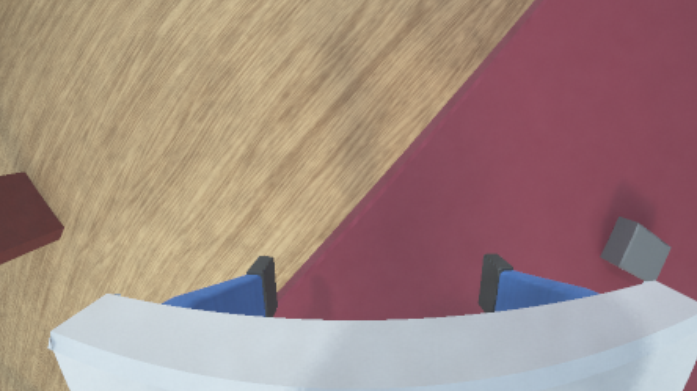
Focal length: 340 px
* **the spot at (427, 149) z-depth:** 7 inches
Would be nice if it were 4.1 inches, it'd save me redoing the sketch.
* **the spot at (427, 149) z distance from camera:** 7 inches
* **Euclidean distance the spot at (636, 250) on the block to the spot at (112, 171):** 50.4 inches
